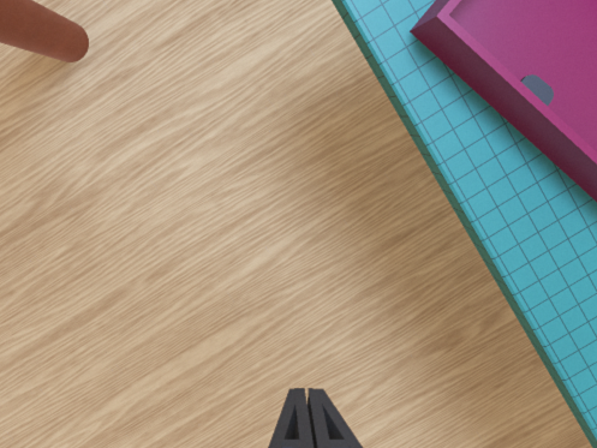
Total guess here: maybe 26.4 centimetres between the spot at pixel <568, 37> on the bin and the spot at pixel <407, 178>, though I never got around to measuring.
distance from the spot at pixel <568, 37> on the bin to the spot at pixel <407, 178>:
89.2 centimetres
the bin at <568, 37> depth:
37.1 centimetres
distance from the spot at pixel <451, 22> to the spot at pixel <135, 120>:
99.6 centimetres
